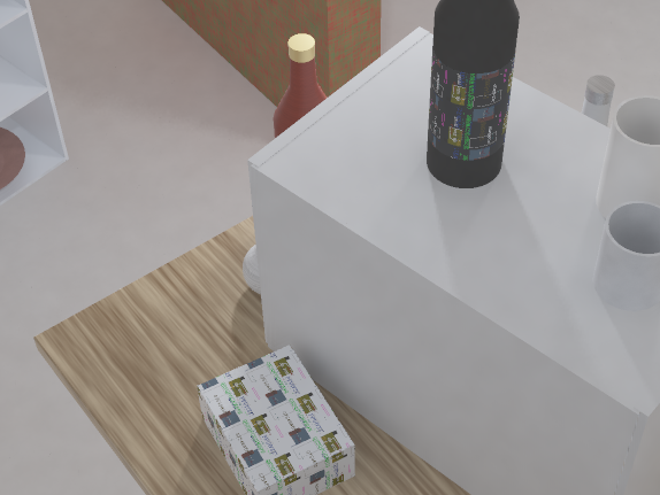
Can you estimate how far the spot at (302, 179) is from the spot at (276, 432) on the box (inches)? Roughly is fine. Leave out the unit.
11
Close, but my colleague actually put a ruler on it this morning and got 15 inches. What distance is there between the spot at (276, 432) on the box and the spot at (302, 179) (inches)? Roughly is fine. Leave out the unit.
15
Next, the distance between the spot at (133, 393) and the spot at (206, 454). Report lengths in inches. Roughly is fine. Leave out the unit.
6
